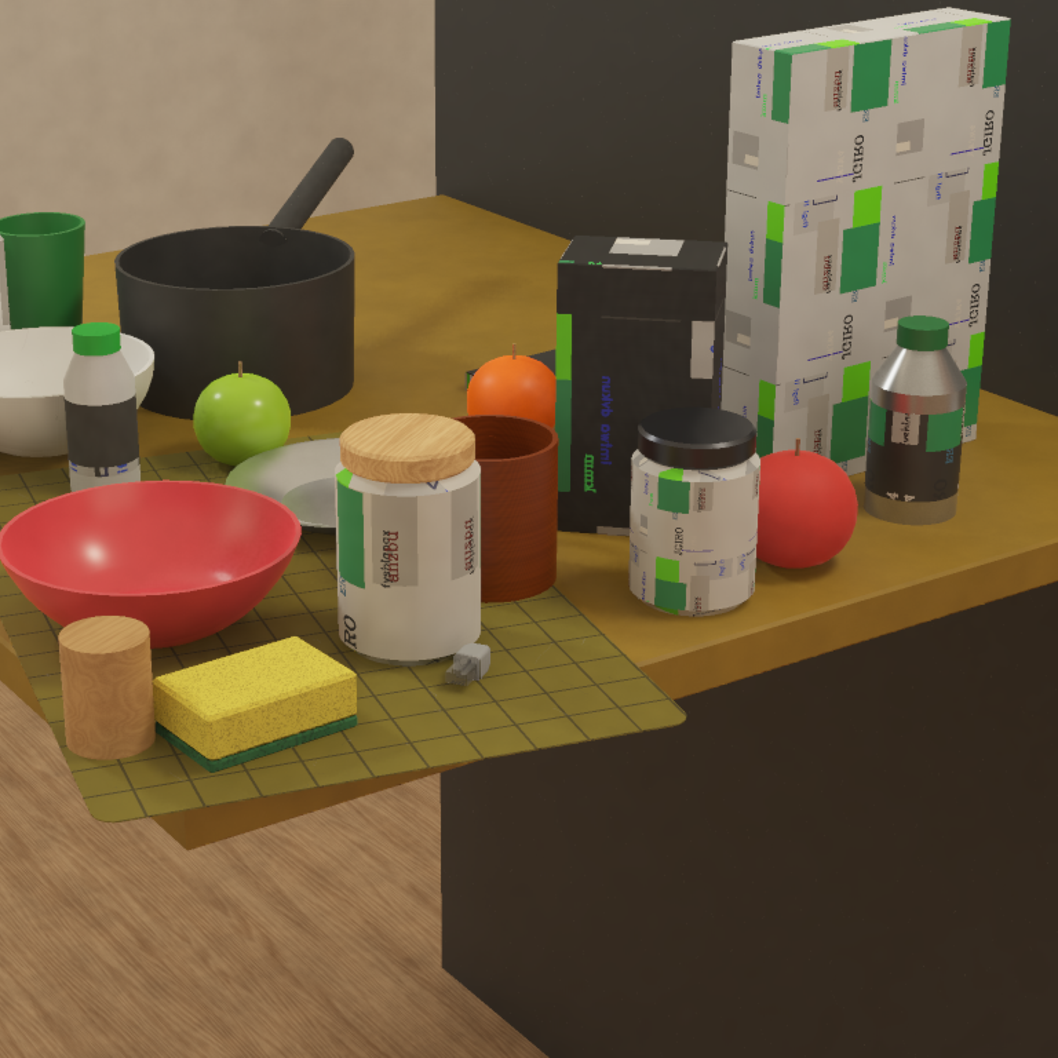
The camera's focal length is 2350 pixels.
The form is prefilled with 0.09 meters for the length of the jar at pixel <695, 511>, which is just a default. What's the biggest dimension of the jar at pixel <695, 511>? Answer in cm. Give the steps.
Distance ≈ 130.1 cm
Edge pixels: (692, 615), (697, 408)
Size in pixels = √((697 − 692)² + (615 − 408)²) = 207 px
Real size = distance × size in pixels ÷ focal length = 130.1 × 207 ÷ 2350 = 11.5 cm
